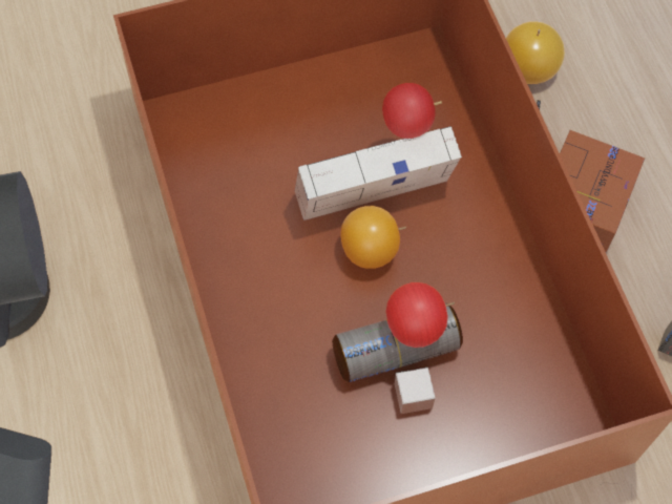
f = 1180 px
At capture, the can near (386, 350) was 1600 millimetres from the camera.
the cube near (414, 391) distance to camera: 1595 millimetres.
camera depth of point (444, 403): 1634 millimetres.
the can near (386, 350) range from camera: 1600 millimetres.
